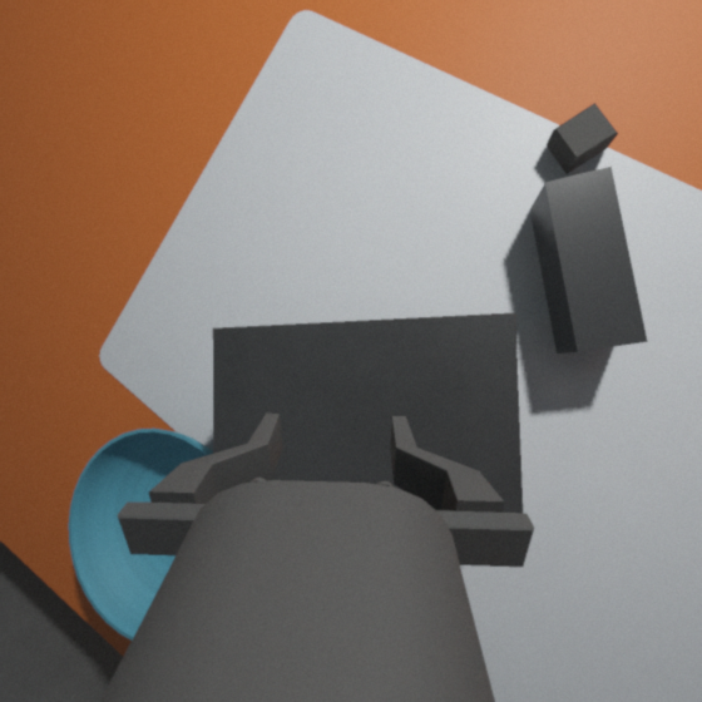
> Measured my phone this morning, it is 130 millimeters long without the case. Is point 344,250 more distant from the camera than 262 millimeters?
yes
